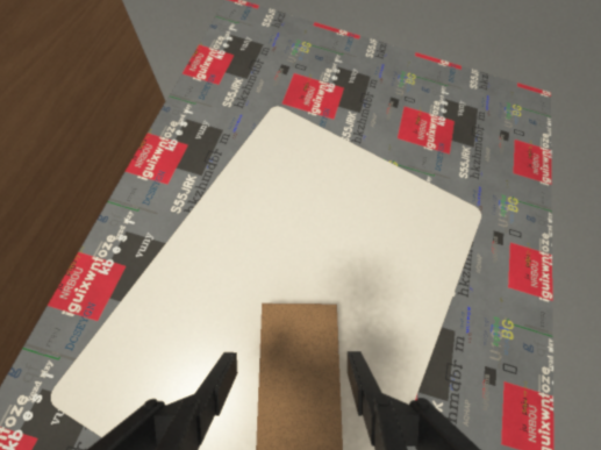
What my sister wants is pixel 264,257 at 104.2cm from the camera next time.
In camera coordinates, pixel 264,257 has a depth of 35.1cm.
